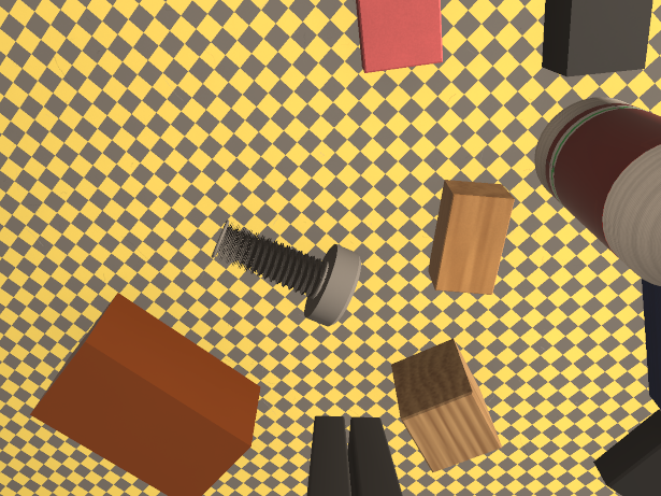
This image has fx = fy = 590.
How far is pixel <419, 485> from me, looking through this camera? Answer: 363 millimetres.
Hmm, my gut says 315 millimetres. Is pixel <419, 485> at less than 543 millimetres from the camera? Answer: Yes.
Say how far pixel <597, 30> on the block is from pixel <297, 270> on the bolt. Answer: 155 millimetres.
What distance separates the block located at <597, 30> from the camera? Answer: 230 millimetres.
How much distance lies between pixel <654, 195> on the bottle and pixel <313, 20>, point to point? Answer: 149 millimetres.
